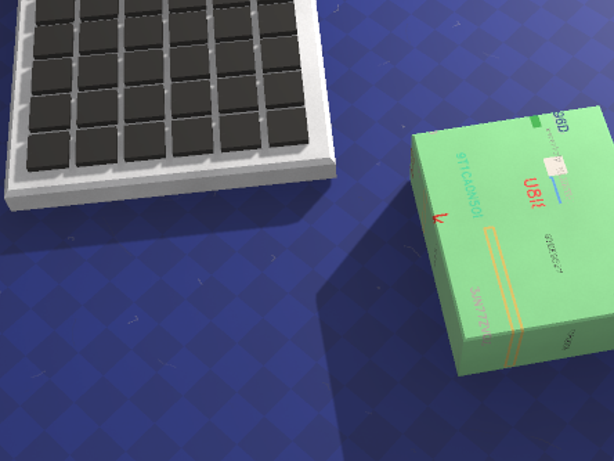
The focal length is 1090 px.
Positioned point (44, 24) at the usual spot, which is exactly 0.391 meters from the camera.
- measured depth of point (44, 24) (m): 0.391
